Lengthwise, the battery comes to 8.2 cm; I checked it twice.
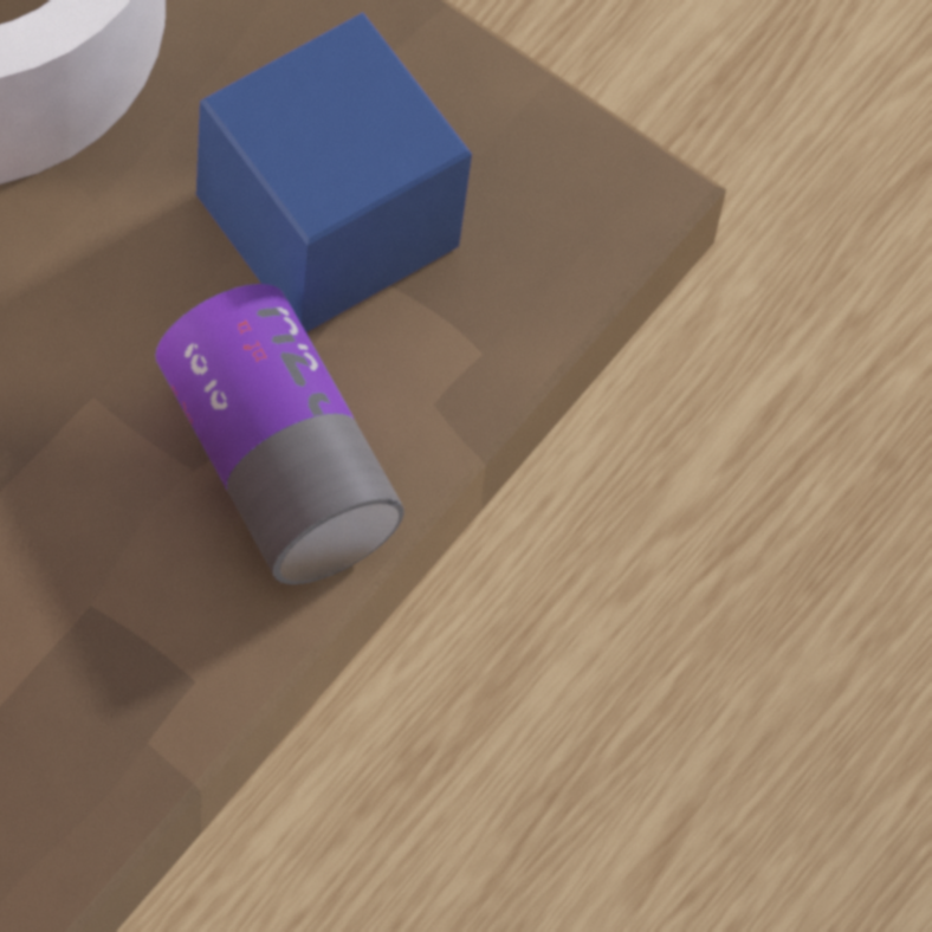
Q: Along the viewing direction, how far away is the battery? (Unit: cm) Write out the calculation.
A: True size = 8.2 cm, as given
Endpoints: (206, 302), (351, 565)
Size in pixels = √((351 - 206)² + (565 - 302)²) = 300 px
Focal length ≈ 4950 px
Distance from the camera = focal length · true size / size in pixels = 4950 · 8.2 / 300 = 135.3 cm
